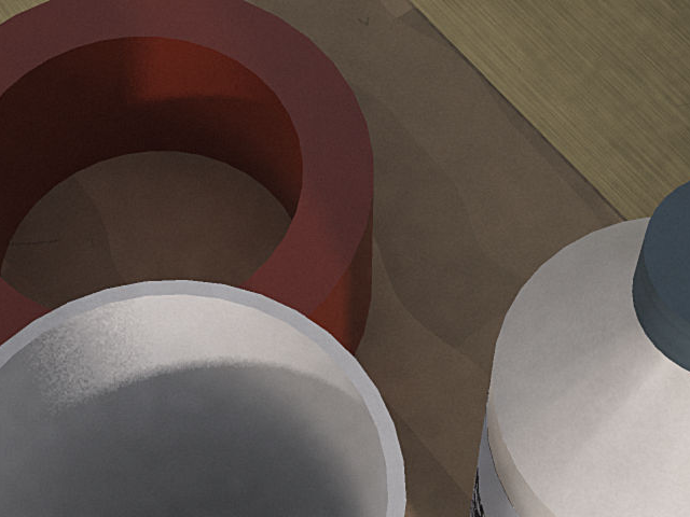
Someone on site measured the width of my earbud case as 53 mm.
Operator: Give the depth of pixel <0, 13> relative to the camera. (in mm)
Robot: 1269 mm.
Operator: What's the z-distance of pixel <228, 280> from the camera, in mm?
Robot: 436 mm.
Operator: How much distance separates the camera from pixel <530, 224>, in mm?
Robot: 444 mm.
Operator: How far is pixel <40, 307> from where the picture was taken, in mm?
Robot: 378 mm.
